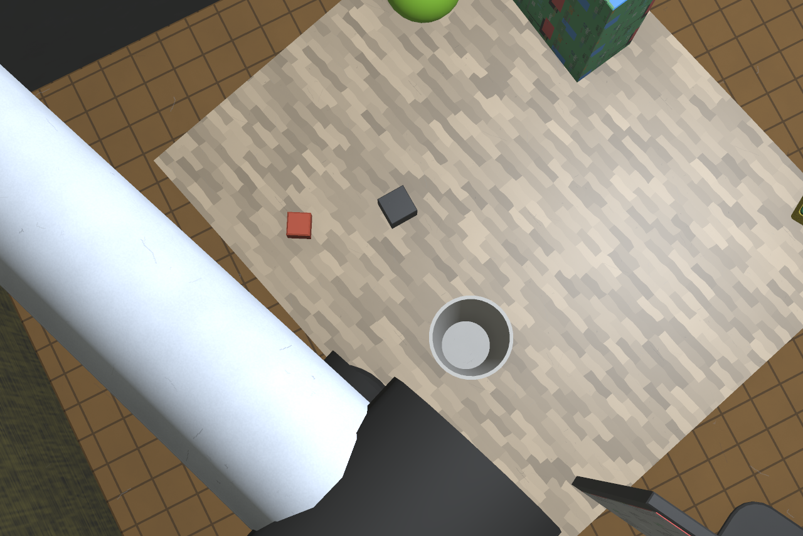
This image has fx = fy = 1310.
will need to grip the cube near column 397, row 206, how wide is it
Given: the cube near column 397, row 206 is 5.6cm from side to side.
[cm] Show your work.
Real span = 5.6 cm (given)
There's nothing to calculate: the width is 5.6 cm.
